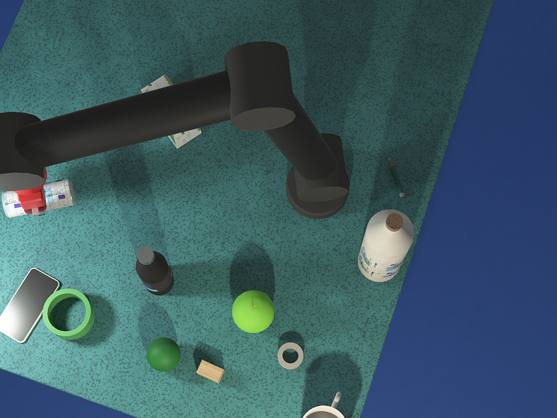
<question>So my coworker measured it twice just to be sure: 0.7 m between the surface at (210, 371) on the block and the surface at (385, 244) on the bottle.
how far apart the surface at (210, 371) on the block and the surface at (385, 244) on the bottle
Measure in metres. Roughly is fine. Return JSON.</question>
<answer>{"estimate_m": 0.7}</answer>
